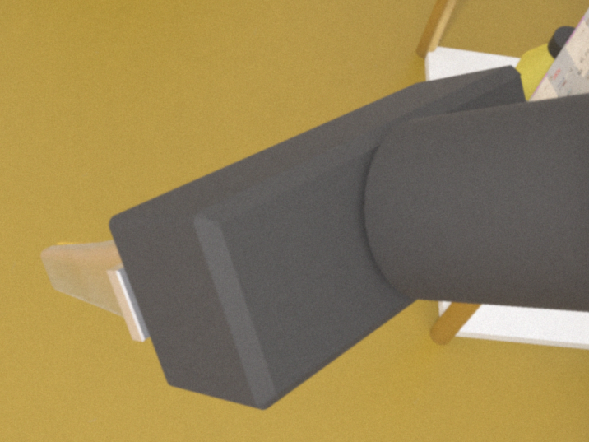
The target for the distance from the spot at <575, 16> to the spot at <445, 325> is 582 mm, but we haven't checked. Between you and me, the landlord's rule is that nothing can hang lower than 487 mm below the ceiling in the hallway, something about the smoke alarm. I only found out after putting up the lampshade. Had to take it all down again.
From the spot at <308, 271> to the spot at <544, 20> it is 753 mm.
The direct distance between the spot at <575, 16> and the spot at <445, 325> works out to 438 mm.
